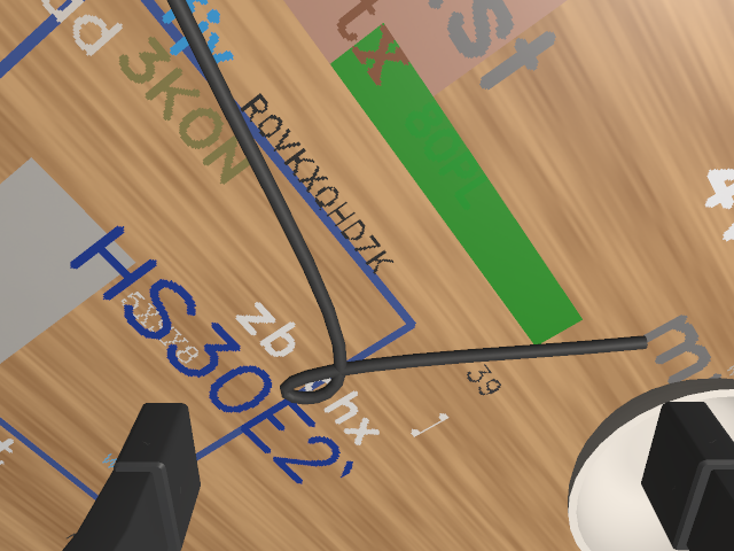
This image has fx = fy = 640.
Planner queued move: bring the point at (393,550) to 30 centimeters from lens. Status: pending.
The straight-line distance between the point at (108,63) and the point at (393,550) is 22.2 centimeters.
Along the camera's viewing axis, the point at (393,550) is 28.2 centimeters out.
